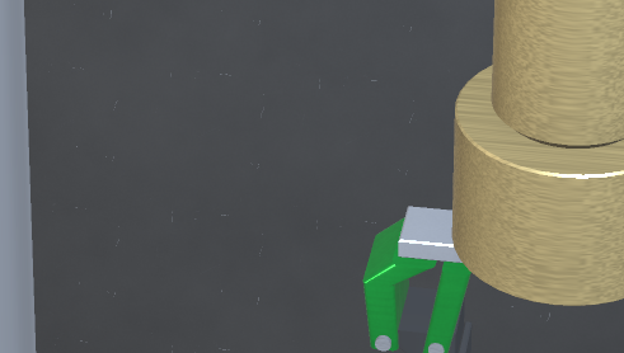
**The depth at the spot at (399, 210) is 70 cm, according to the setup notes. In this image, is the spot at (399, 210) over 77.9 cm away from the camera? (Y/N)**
N

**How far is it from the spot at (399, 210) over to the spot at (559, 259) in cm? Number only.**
26.1

